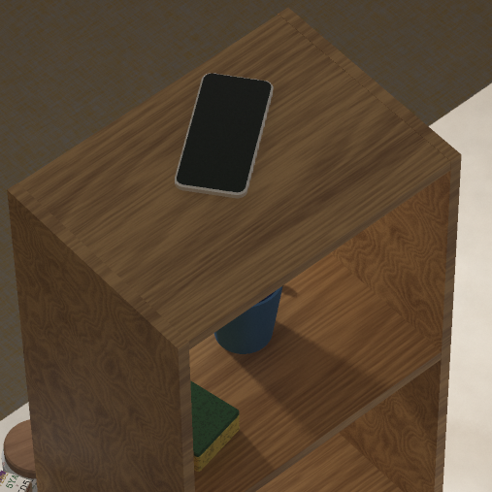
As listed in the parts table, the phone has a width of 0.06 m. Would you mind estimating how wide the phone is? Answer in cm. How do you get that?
Physical size = 6.0 cm (as stated)
Answer: 6.0 cm
